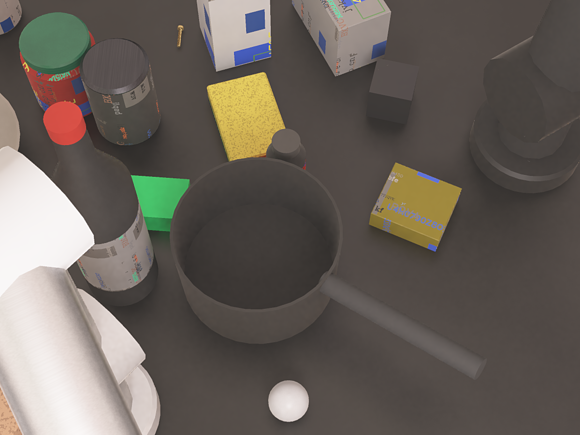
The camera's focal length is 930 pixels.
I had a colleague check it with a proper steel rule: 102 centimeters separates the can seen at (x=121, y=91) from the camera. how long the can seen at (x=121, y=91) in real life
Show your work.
Depth = 102.0 cm (given)
Endpoints: (105, 39), (139, 143)
Apparent span = √((139 - 105)² + (143 - 39)²) = 109 px
Actual span = depth × apparent span / focal length = 102.0 × 109 / 930 = 12.0 cm
